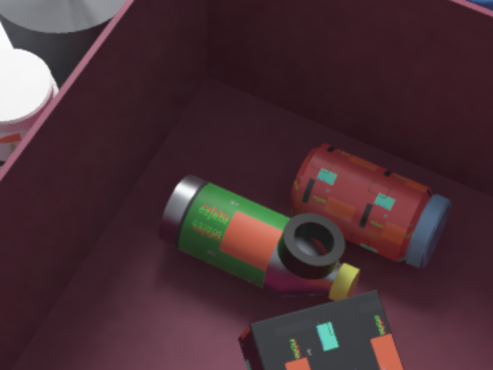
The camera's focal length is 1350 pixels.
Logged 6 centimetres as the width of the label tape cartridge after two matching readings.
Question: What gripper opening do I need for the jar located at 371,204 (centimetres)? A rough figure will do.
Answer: That'd be about 6 centimetres.

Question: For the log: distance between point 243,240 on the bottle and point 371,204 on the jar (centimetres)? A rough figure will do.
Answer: Around 10 centimetres, point to point.

